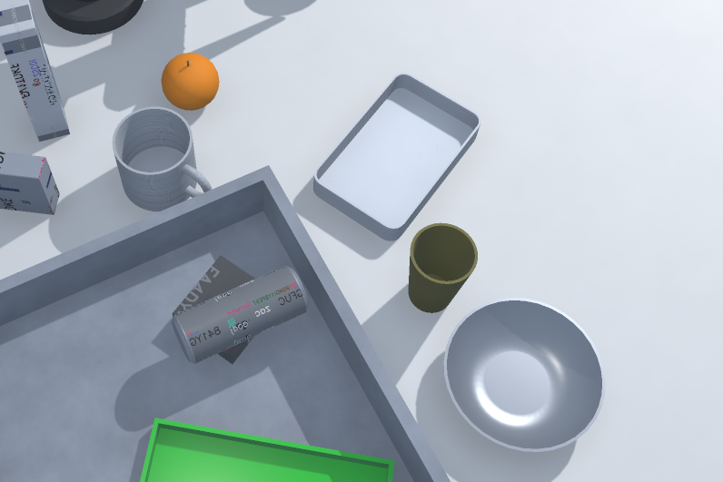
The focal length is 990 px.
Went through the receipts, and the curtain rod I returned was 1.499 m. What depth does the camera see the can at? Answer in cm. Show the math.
Real size ≈ 13.6 cm
Edge pixels: (179, 341), (302, 285)
Size in the image = √((302 - 179)² + (341 - 285)²) = 135 px
Distance from the camera = focal length · real size / size in the image = 990 · 13.6 / 135 = 99.7 cm
